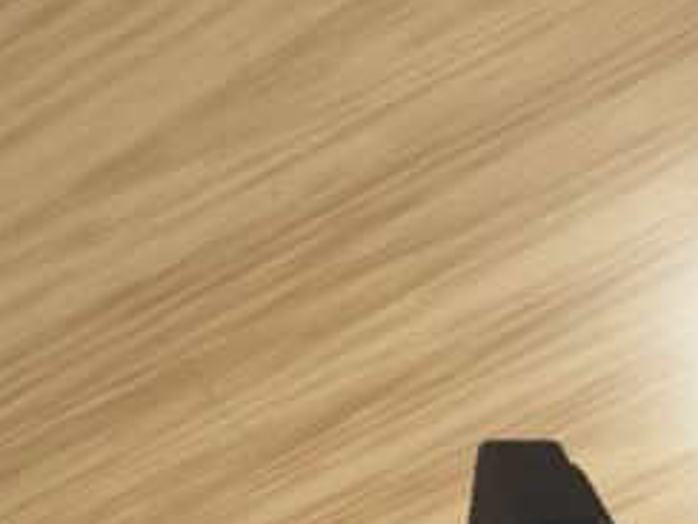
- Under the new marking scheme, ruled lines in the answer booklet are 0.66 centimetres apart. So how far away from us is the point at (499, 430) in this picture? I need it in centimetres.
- 24.9 centimetres
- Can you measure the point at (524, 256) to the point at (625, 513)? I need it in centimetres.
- 6.8 centimetres
